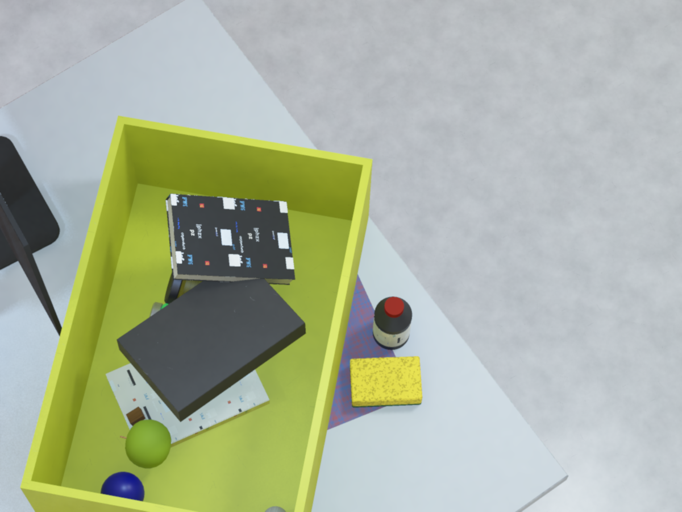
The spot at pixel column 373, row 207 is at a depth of 3.58 m.
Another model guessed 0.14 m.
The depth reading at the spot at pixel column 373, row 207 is 3.58 m.
